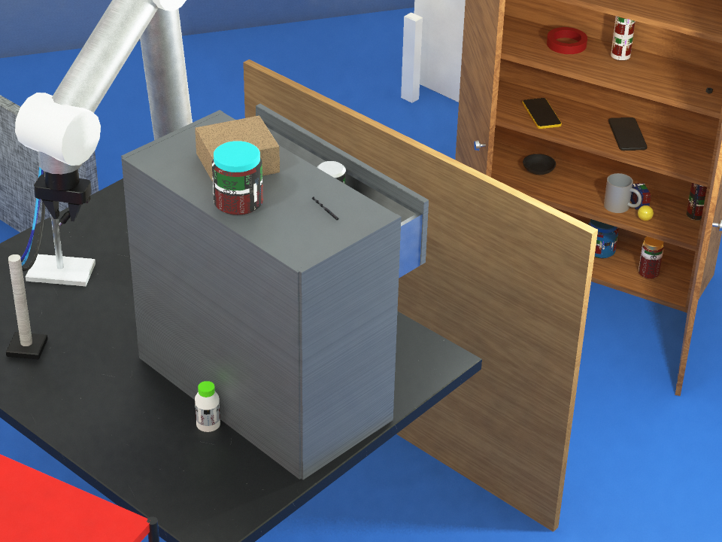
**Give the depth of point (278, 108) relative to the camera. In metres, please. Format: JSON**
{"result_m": 3.72}

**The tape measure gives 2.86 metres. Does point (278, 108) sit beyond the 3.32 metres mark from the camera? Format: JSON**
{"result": false}

